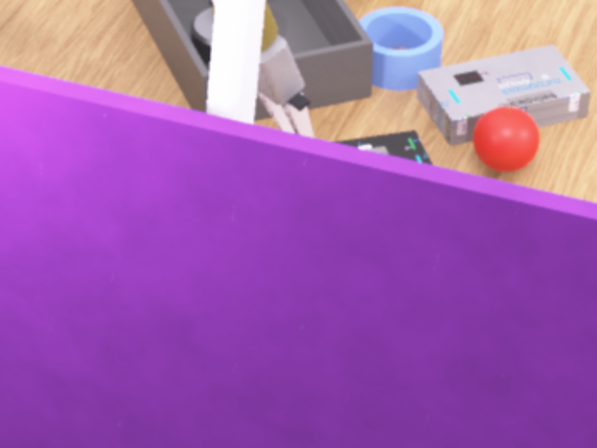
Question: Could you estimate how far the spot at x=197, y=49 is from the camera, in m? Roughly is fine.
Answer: 2.7

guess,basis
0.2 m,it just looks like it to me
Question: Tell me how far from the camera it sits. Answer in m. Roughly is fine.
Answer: 2.7

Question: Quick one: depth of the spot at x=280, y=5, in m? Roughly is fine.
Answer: 2.8

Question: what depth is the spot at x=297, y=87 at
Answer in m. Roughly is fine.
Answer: 2.3

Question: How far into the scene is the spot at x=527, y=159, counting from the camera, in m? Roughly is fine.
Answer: 2.5

